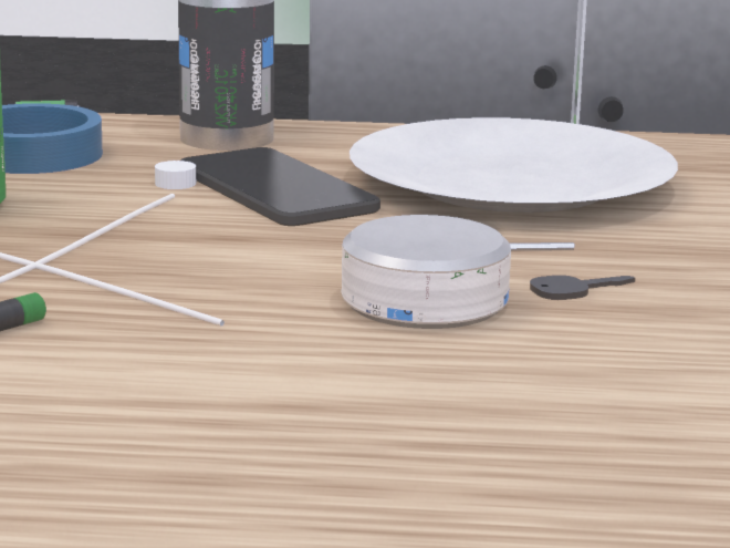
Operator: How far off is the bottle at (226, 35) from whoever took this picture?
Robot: 114.4 cm
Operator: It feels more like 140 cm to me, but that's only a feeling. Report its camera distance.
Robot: 114.4 cm
